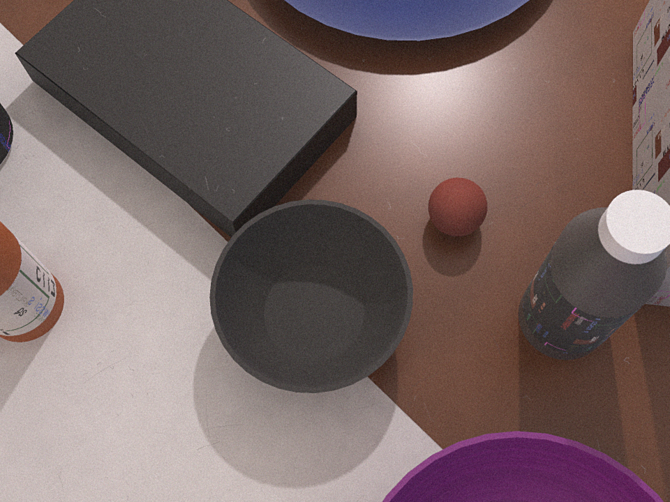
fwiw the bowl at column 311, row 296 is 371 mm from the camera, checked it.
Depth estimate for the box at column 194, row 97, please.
383 mm.
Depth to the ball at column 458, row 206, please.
361 mm.
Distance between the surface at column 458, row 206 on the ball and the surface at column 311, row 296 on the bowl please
74 mm.
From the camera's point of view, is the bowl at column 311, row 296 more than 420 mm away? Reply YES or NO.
NO.
